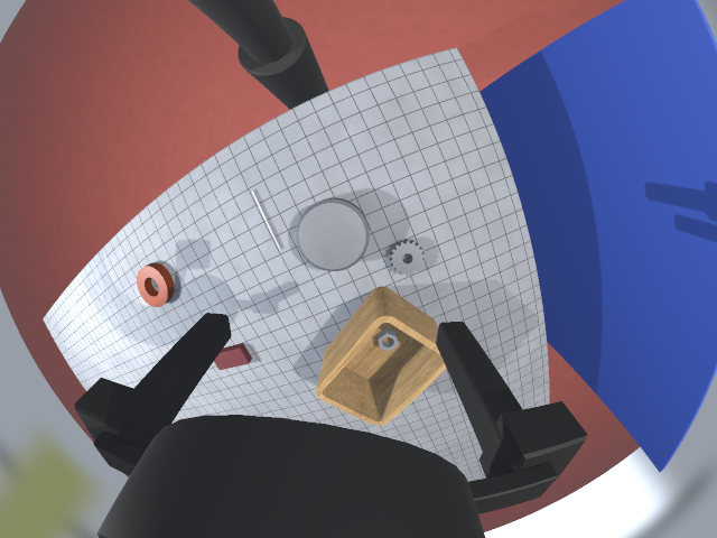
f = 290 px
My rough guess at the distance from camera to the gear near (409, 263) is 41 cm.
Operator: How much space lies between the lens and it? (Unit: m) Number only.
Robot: 0.35
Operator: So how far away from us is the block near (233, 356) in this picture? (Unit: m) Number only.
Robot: 0.398
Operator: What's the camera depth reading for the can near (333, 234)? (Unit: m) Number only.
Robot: 0.32
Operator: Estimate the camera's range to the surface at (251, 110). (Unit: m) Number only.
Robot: 1.13
